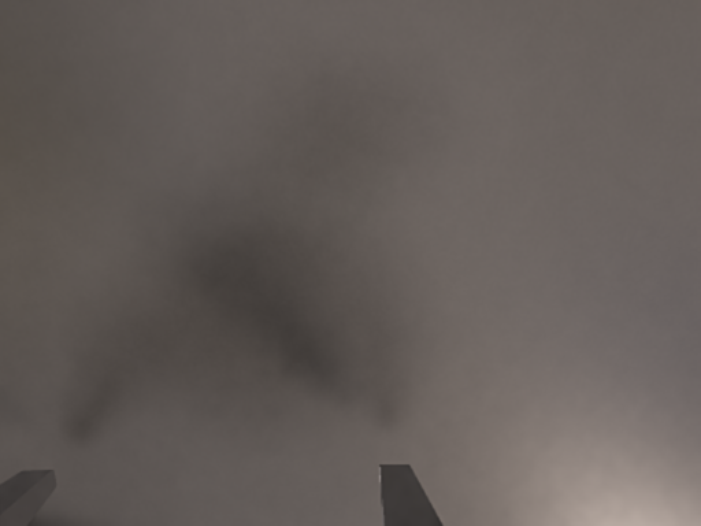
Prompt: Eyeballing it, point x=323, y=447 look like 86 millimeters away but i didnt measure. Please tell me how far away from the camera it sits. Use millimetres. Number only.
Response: 98

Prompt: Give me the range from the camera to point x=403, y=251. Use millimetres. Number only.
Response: 88

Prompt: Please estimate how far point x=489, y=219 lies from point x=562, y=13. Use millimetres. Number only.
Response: 35

